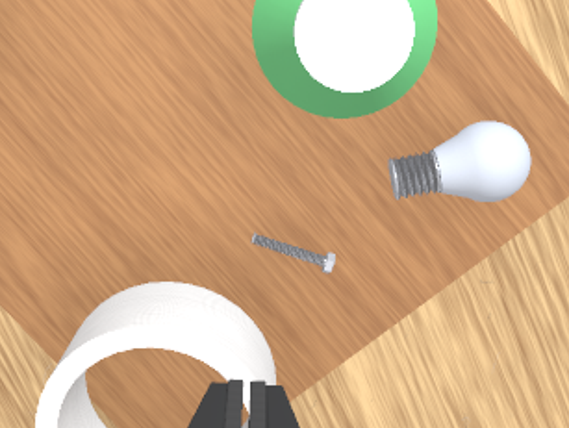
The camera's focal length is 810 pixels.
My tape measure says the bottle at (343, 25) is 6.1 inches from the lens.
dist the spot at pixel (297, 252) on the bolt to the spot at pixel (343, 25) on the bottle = 4.3 inches.
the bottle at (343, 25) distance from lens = 6.1 inches.
